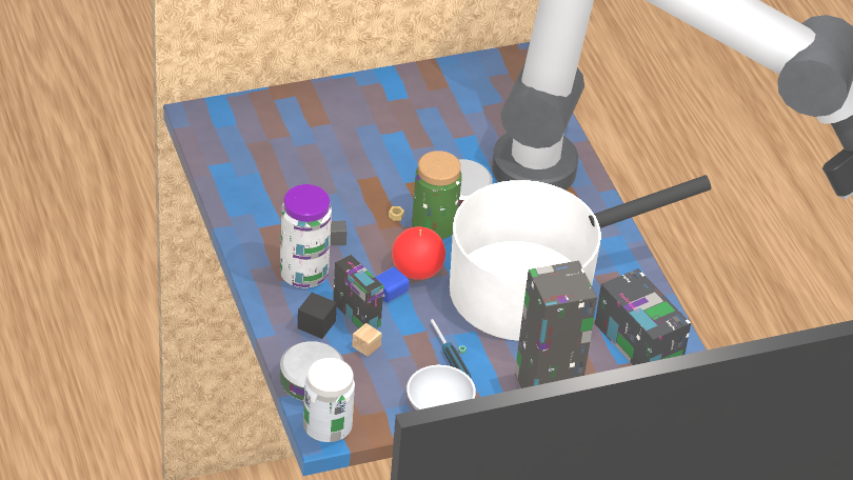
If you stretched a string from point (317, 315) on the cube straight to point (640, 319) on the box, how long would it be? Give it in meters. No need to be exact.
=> 0.4 meters
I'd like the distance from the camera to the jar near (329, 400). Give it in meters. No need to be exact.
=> I'd estimate 3.1 meters.
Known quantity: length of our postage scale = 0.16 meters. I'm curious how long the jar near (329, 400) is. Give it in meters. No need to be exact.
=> Estimated 0.1 meters.
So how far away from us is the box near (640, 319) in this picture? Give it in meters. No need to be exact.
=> 3.3 meters from the camera.
